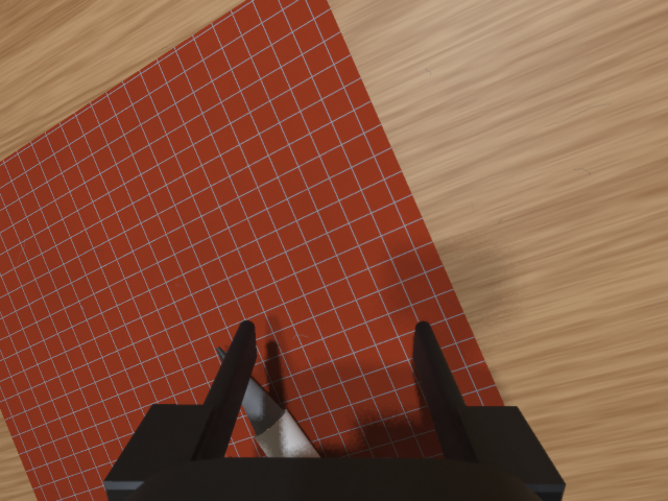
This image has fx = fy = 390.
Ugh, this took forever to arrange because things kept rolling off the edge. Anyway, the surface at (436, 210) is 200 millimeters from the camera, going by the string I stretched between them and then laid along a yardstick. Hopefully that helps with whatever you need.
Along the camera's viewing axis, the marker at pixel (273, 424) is 207 millimeters out.
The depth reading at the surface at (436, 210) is 200 millimeters.
